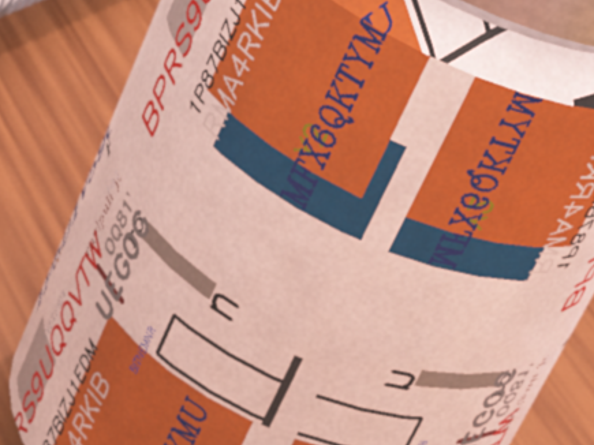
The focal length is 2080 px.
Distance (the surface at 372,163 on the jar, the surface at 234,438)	46 mm.
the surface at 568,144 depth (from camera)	254 mm.
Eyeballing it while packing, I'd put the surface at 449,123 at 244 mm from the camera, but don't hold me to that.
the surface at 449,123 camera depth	250 mm.
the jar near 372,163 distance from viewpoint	254 mm.
